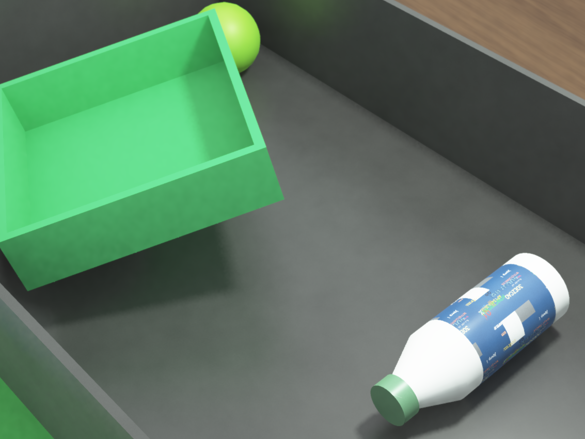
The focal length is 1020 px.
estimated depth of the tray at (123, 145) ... 31in
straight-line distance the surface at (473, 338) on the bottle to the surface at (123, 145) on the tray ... 12in
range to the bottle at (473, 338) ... 26in
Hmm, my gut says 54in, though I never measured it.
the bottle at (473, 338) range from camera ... 26in
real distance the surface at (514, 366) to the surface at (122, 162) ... 13in
